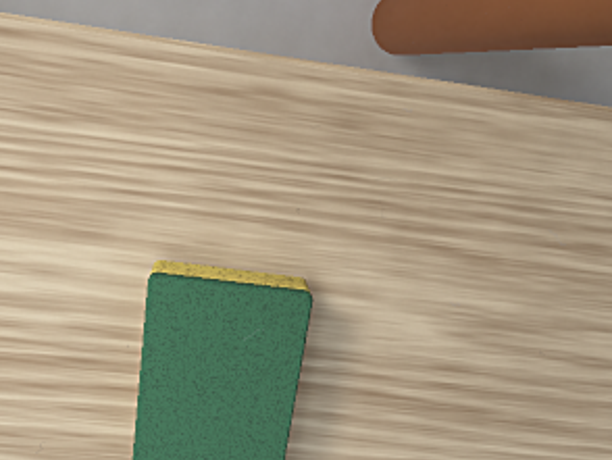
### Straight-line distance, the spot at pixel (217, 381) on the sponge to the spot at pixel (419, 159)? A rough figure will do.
approx. 0.12 m

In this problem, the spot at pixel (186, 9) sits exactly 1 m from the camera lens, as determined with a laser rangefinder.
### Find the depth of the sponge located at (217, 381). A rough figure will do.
approx. 0.26 m

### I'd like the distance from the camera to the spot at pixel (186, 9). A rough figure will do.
1 m

